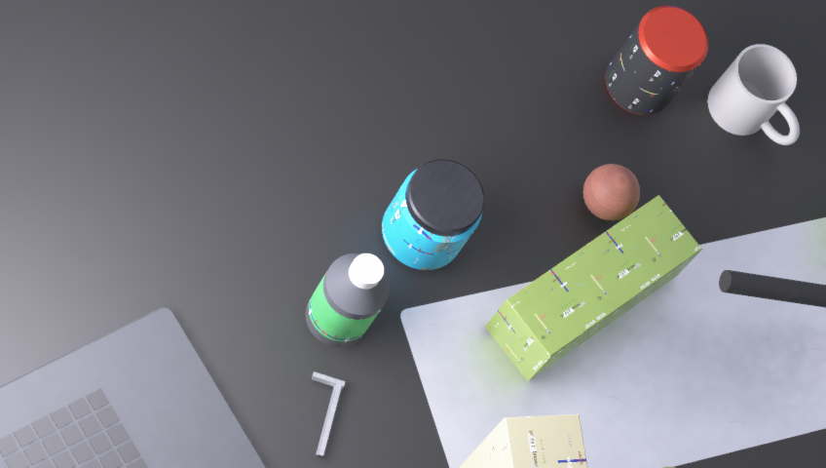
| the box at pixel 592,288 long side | 0.22 m |
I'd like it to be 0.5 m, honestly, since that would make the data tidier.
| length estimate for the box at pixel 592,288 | 0.22 m |
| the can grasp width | 0.07 m |
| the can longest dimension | 0.12 m |
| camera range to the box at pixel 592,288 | 2.42 m |
